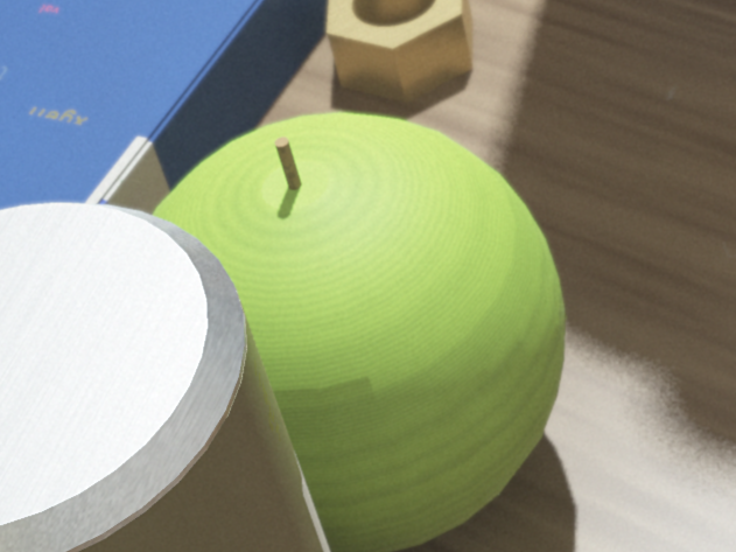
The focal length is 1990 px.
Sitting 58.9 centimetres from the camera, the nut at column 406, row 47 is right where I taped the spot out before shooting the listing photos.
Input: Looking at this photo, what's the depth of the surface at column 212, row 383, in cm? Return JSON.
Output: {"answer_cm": 32.3}
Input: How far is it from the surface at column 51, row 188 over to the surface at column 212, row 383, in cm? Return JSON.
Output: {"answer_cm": 24.3}
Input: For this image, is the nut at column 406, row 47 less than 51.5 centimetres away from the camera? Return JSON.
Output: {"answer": false}
